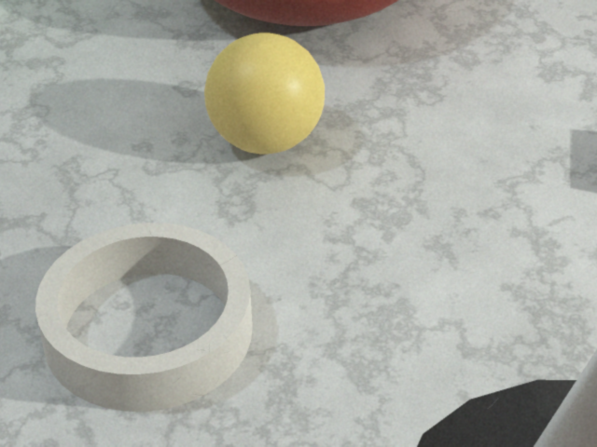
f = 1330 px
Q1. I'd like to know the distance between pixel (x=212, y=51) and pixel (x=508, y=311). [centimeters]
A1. 25.9 centimeters.

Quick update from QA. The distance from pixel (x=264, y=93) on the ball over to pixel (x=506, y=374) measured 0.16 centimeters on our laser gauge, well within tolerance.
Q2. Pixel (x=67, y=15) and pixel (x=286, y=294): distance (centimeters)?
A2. 27.7 centimeters.

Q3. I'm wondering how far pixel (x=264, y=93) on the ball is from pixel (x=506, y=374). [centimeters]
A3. That 0.16 centimeters doesn't fit this picture. I'd estimate 18.5 centimeters.

